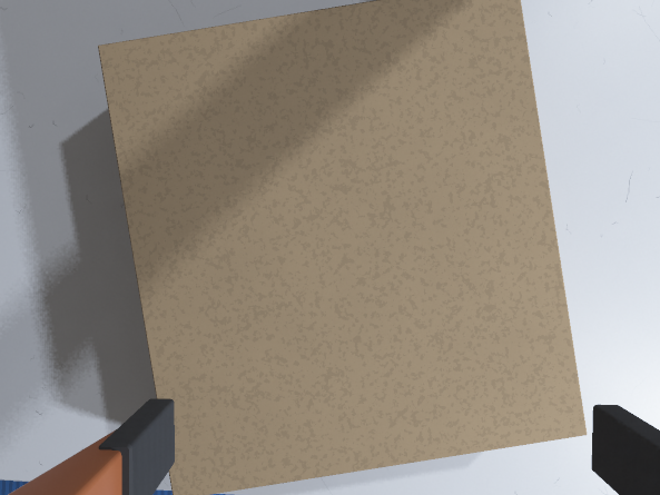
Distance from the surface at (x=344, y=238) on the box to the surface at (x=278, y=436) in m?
Roughly 0.109 metres in a straight line.
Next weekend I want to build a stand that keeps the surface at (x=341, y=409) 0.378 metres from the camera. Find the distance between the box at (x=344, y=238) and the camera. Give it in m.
It's about 0.203 metres away.
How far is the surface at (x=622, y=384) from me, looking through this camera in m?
It's roughly 0.258 metres from the lens.
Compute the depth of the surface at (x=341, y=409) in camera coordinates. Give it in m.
About 0.206 metres.
